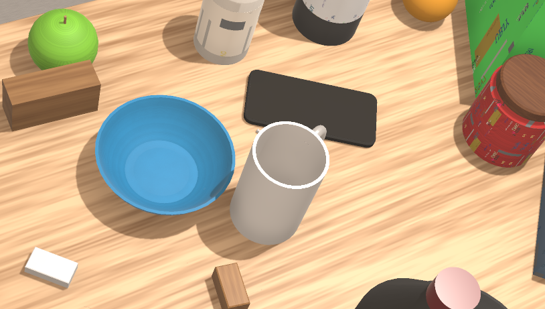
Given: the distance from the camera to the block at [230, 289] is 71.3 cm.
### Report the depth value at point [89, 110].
78.4 cm.

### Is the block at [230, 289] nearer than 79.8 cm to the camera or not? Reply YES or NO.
YES.

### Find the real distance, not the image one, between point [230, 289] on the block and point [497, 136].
26.4 cm.

